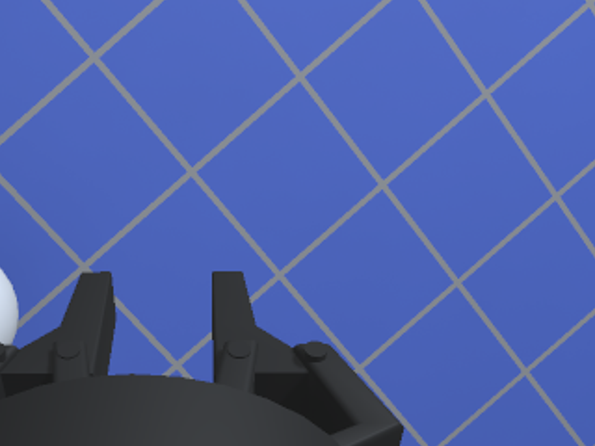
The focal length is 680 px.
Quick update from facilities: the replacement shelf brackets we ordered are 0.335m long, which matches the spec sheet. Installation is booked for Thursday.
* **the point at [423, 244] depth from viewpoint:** 0.251m
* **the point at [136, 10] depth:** 0.208m
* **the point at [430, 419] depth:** 0.263m
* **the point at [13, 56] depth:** 0.199m
